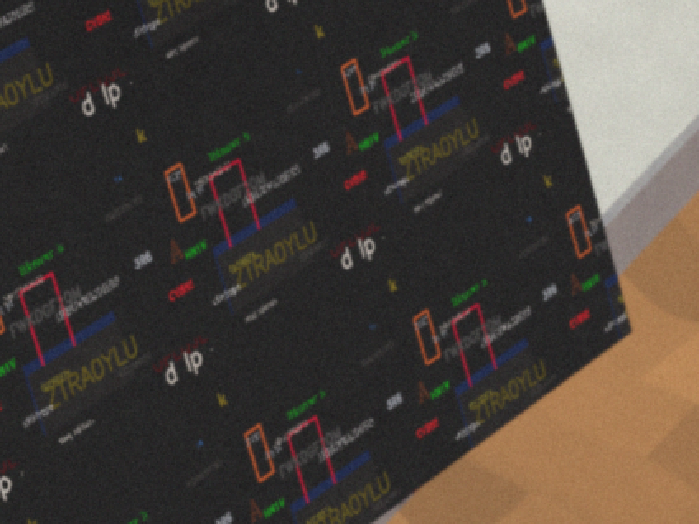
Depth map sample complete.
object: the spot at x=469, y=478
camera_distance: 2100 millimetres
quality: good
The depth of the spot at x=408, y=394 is 1006 millimetres.
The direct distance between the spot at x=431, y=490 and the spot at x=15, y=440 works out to 1201 millimetres.
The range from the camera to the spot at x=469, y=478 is 2100 millimetres.
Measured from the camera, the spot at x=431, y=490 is 2094 millimetres away.
